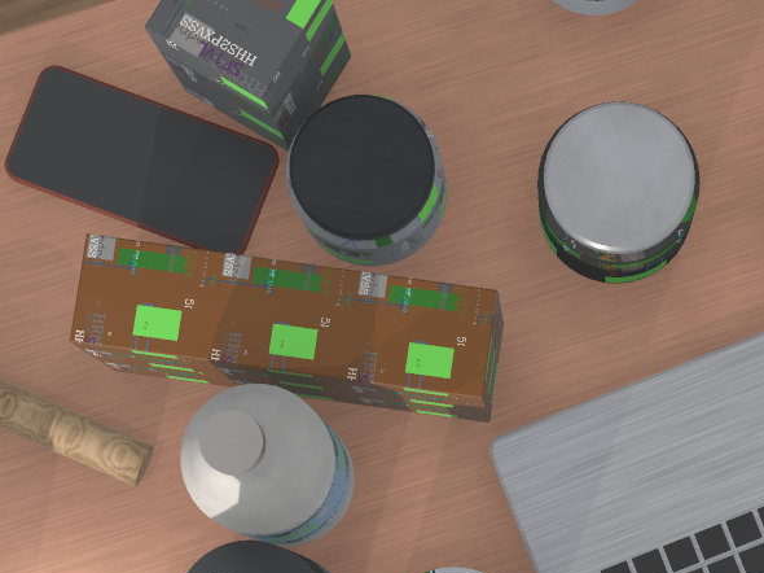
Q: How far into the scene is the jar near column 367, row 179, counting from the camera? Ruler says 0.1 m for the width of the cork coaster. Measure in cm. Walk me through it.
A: Physical size ≈ 8.3 cm
Endpoints: (302, 218), (434, 141)
Size in the image = √((434 − 302)² + (218 − 141)²) = 153 px
Focal length ≈ 3080 px
Distance = focal length × physical size ÷ size in the image = 3080 × 8.3 ÷ 153 = 167.1 cm
